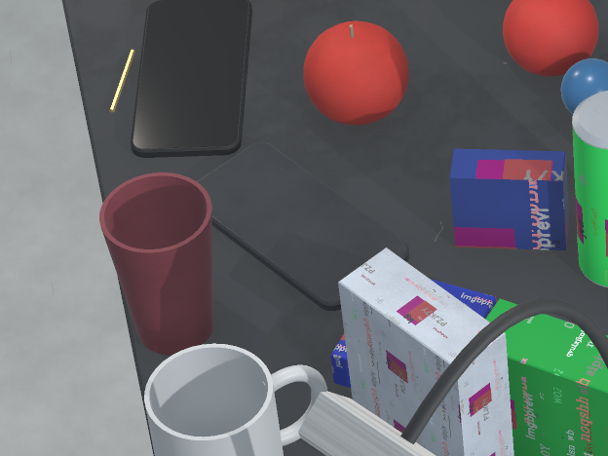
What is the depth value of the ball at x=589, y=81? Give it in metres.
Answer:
Approx. 2.17 meters
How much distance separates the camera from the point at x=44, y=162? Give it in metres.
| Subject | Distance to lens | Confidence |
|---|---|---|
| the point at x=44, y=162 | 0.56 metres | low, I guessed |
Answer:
Approx. 3.55 meters
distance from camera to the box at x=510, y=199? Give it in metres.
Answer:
Approx. 2.09 meters
